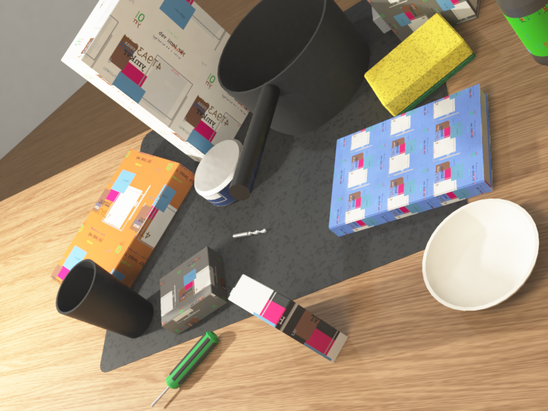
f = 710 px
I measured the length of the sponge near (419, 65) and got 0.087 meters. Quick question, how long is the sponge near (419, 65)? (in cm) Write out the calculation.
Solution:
Physical size ≈ 8.7 cm (your figure)
There's nothing to calculate: the length is 8.7 cm.
